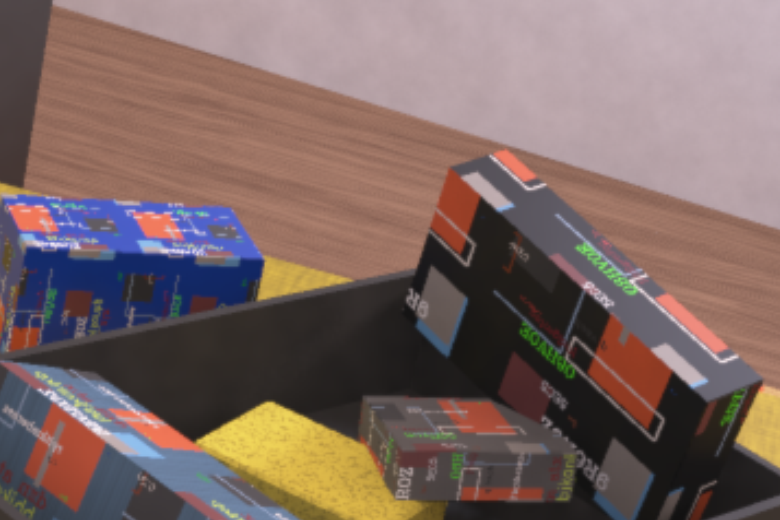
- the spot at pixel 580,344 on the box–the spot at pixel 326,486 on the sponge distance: 13.8 cm
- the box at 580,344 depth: 119.1 cm
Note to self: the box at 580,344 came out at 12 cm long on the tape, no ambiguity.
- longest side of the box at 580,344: 12 cm
